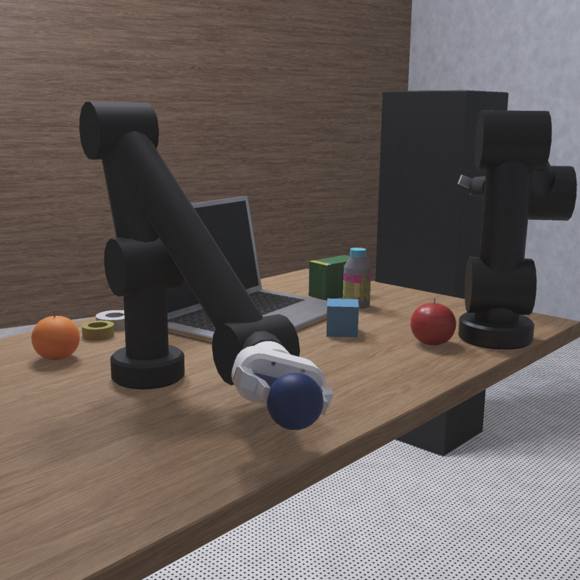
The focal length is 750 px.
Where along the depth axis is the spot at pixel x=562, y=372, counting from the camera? The spot at pixel x=562, y=372 sits about 3460 millimetres away.
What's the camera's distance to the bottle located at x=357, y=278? Roughly 1403 millimetres from the viewpoint.
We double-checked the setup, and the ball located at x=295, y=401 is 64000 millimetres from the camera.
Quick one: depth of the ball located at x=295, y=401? That 64000 millimetres doesn't fit this picture. I'd estimate 718 millimetres.
